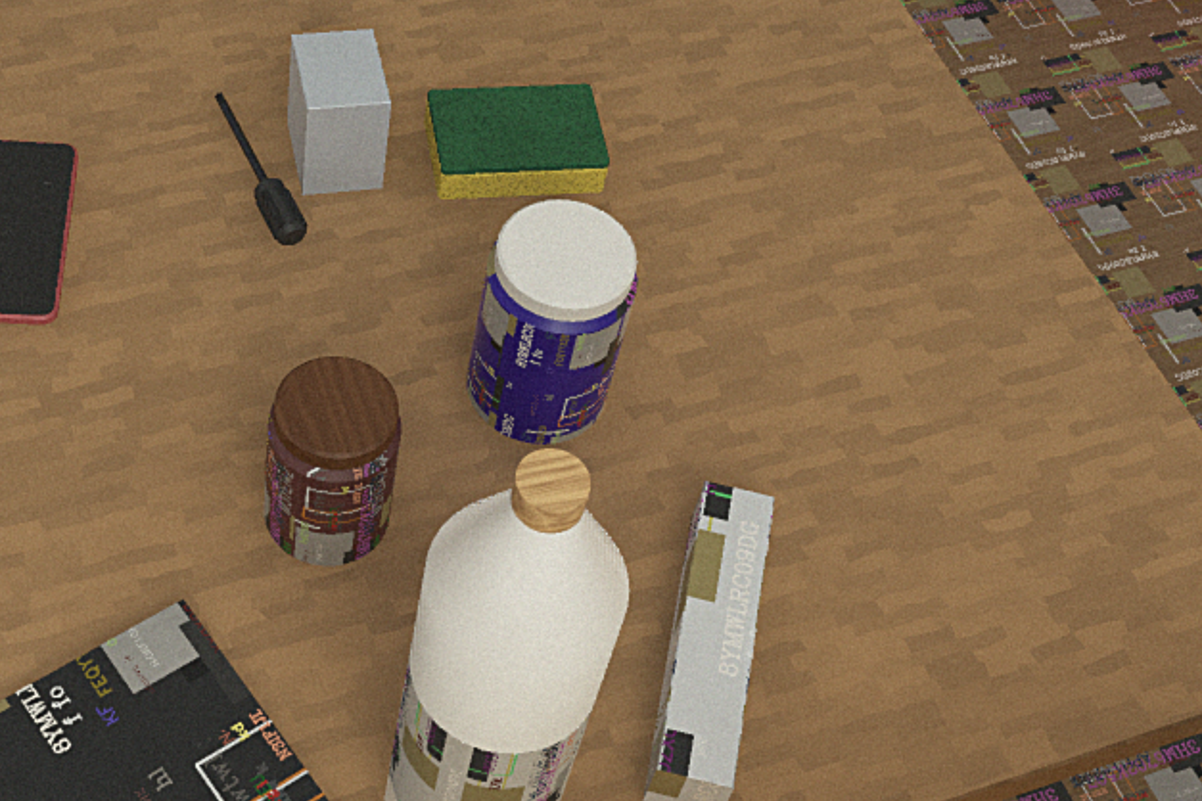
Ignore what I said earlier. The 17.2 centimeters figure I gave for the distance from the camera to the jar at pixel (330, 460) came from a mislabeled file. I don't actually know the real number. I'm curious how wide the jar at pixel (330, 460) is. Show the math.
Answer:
Depth ~ 103.7 cm
Endpoints: (267, 458), (396, 463)
Apparent size = sqrt((396 - 267)**2 + (463 - 458)**2) = 129 px
Focal length ~ 1980 px
Actual size = depth * apparent size / focal length = 103.7 * 129 / 1980 = 6.8 cm
